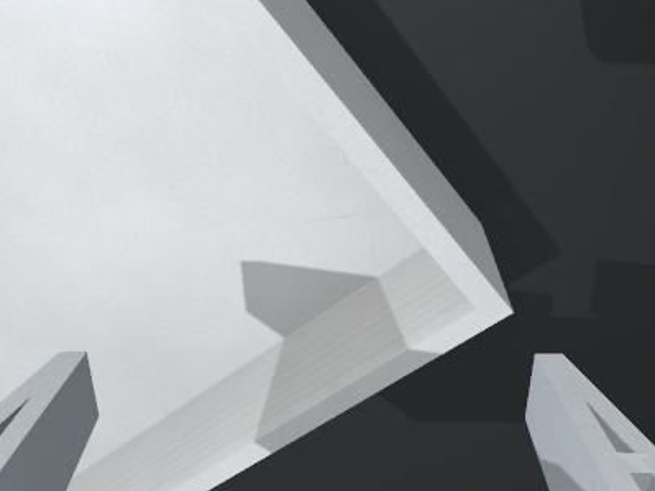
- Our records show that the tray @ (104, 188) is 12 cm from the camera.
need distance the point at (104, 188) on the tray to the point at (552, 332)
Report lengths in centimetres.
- 9 cm
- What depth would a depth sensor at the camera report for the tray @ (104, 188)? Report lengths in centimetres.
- 12 cm
